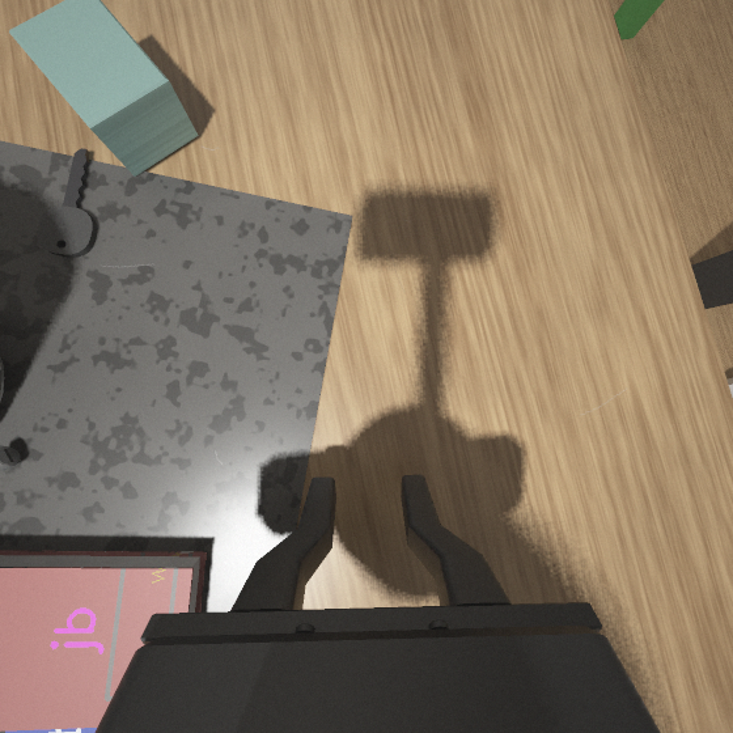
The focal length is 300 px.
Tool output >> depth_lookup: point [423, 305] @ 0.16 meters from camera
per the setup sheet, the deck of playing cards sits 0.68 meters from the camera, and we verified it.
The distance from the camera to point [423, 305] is 0.16 meters.
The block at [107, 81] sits 0.12 meters from the camera.
